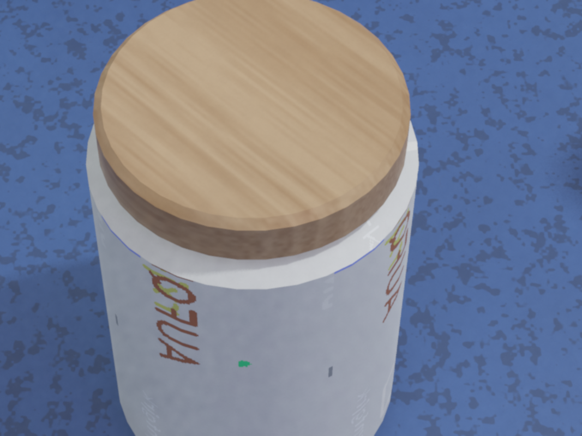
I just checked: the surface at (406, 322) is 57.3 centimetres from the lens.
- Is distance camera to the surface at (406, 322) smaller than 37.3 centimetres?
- no
